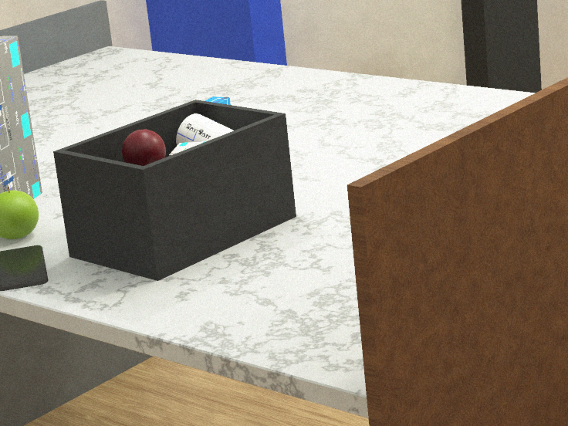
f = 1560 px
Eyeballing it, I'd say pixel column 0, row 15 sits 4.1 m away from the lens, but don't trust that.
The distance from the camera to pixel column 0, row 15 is 4.94 m.
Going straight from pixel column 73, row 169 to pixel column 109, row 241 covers 0.12 m.
